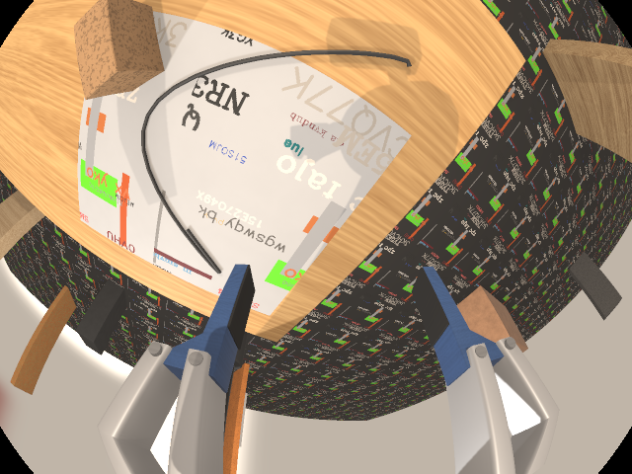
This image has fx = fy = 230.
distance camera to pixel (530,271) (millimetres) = 1340
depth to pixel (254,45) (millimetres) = 137
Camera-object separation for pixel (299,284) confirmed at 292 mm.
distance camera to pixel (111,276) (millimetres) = 1289
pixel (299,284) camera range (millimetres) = 292
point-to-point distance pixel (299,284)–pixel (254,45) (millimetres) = 270
